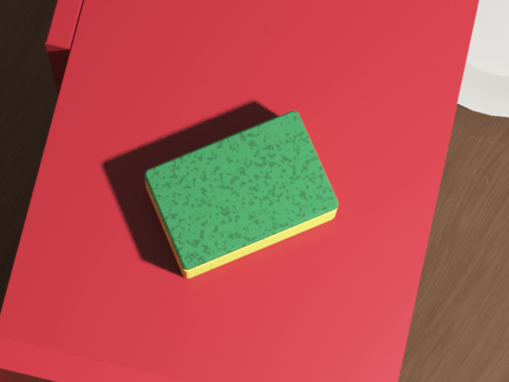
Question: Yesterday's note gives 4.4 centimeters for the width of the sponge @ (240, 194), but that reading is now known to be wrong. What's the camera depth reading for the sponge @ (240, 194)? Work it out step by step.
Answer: Real size ~ 6.0 cm
Endpoints: (219, 140), (263, 246)
Size in pixels = sqrt((263 - 219)**2 + (246 - 140)**2) = 115 px
Focal length ~ 1880 px
Depth = focal length * real size / size in pixels = 1880 * 6.0 / 115 = 98.1 cm
